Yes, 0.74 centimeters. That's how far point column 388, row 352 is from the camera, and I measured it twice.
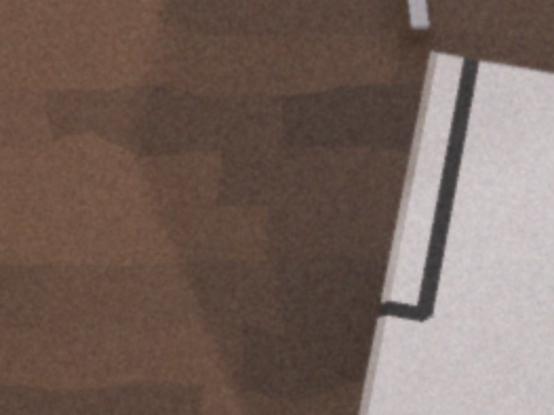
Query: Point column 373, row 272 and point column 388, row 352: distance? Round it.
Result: ~5 centimeters
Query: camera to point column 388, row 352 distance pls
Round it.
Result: That 0.74 centimeters doesn't fit this picture. I'd estimate 22 centimeters.
